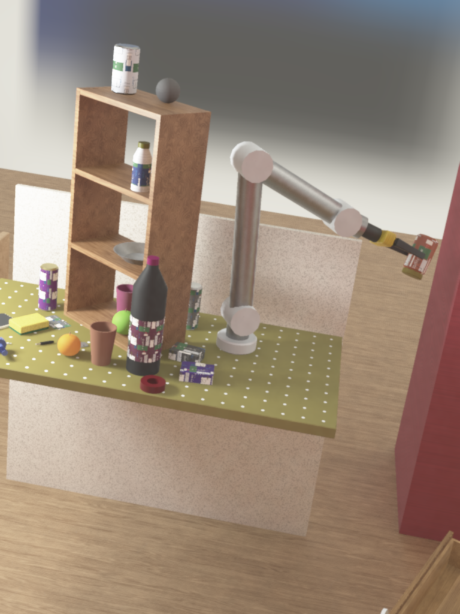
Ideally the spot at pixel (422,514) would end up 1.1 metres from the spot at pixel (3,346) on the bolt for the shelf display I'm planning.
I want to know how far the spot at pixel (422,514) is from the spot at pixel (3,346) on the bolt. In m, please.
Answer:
1.67 m
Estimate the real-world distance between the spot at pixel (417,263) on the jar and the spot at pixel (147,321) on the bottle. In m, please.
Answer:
0.84 m
